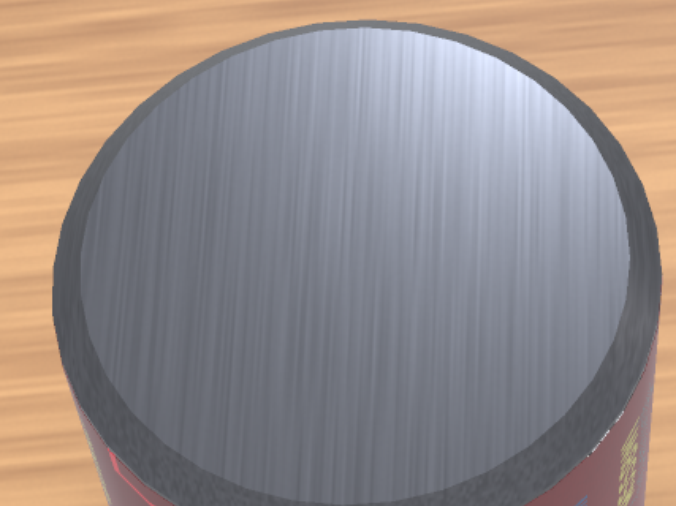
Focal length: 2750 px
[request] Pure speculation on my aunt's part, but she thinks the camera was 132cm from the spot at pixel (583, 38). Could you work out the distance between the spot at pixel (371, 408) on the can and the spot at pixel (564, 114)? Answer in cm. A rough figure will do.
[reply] 5
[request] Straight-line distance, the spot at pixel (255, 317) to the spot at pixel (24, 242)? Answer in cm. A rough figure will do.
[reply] 14
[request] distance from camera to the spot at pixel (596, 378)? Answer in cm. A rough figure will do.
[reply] 32
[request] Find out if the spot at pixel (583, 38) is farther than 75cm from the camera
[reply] nope
